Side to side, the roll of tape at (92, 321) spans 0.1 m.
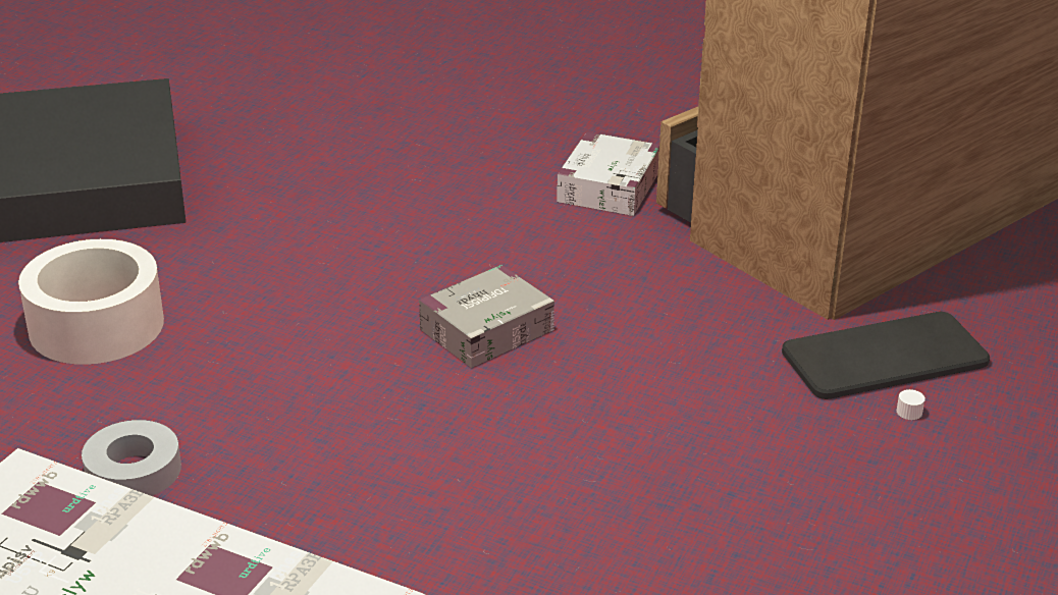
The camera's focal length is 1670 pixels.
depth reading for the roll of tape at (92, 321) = 1.26 m
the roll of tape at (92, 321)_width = 0.1 m
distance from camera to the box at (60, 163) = 1.45 m
